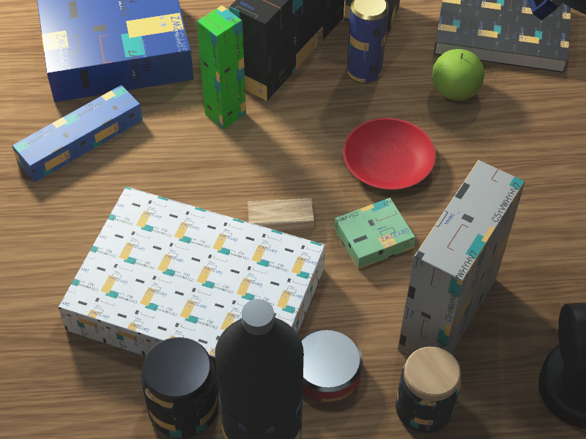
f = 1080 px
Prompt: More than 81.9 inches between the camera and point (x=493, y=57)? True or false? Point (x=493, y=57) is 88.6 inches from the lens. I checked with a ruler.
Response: True

